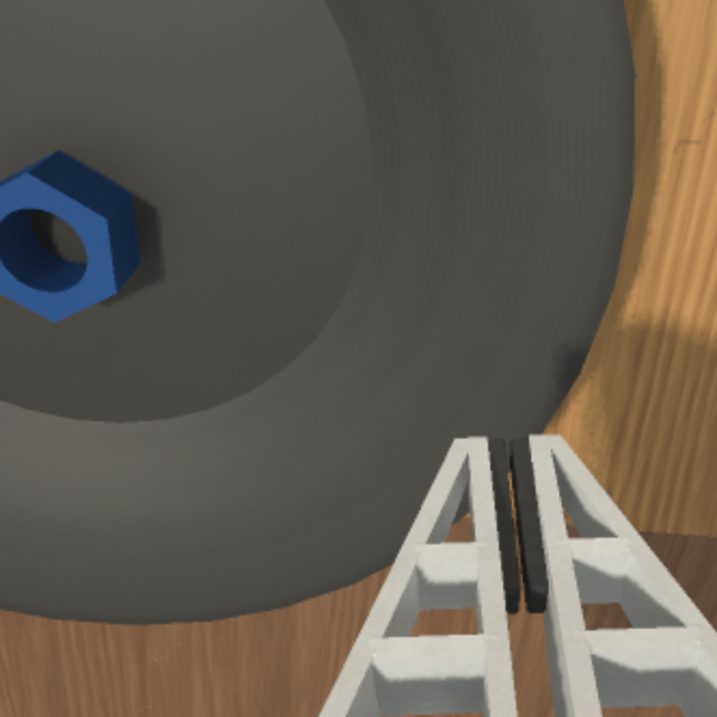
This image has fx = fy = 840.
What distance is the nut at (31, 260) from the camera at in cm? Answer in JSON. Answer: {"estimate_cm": 17}
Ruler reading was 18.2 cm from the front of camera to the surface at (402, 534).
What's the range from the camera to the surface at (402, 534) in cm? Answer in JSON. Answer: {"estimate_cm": 18.2}
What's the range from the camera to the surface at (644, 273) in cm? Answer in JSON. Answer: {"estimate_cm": 16.7}
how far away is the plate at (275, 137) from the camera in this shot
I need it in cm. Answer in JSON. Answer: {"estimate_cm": 15.8}
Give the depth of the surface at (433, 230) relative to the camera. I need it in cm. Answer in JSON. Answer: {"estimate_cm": 15.9}
